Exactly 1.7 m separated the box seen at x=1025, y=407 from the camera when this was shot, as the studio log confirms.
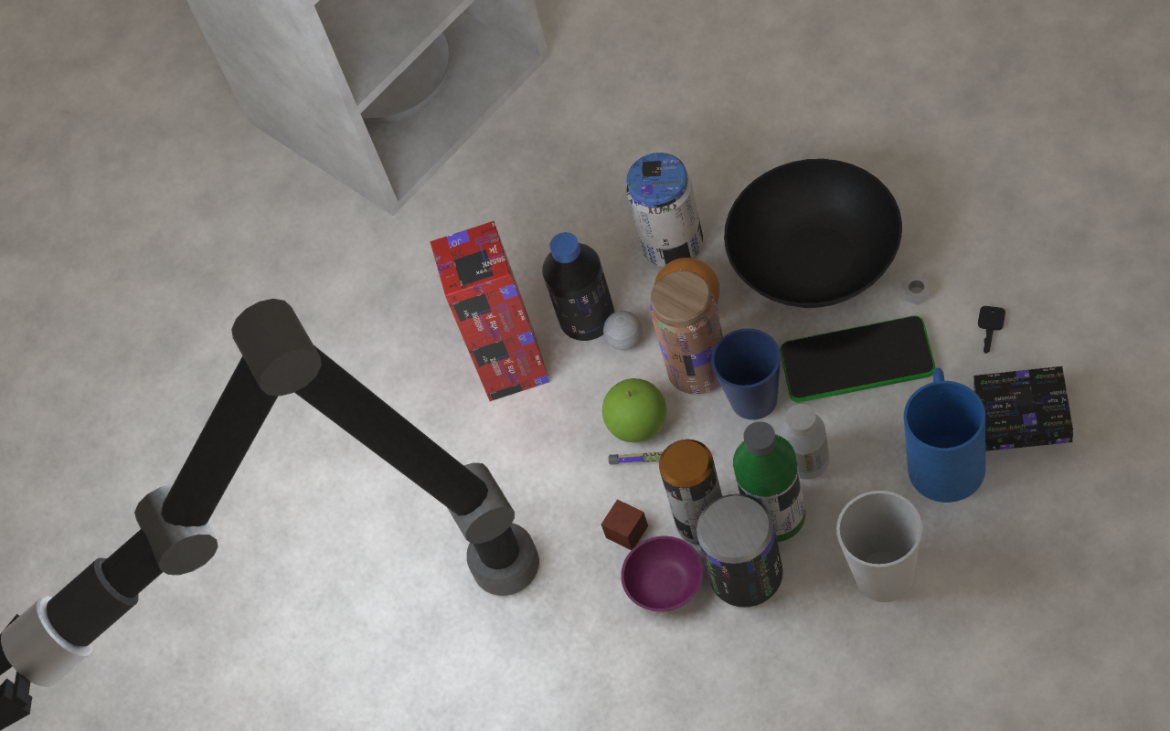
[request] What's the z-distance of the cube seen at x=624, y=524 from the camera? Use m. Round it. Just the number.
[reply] 1.7
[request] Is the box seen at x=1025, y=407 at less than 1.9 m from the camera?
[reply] Yes
